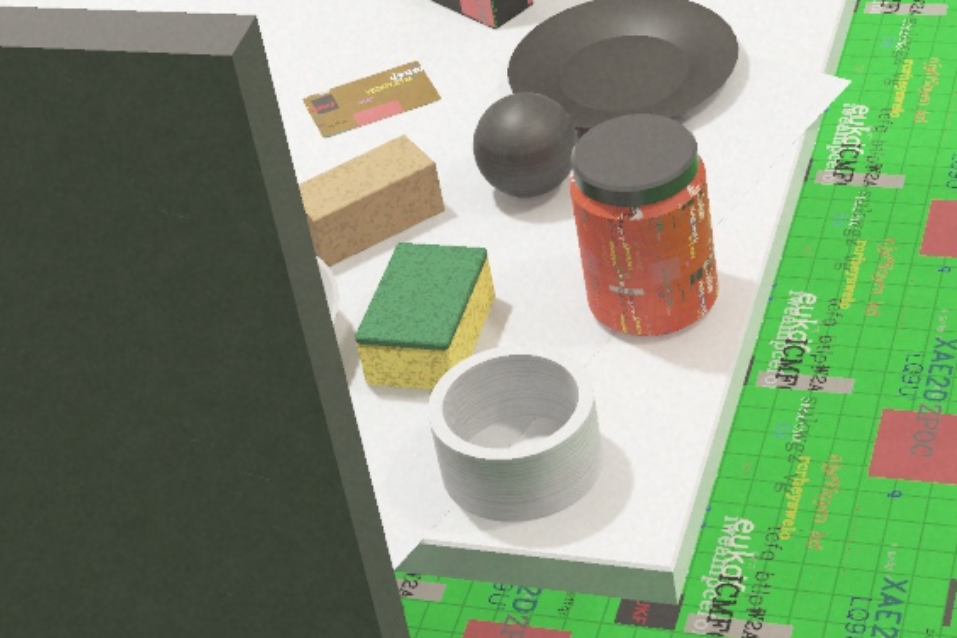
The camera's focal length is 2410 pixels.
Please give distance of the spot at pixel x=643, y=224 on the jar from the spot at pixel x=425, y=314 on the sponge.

0.14 metres

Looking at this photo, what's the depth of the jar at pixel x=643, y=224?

1.35 metres

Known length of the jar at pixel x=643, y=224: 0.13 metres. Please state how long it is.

0.13 metres

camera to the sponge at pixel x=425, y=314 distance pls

1.42 metres

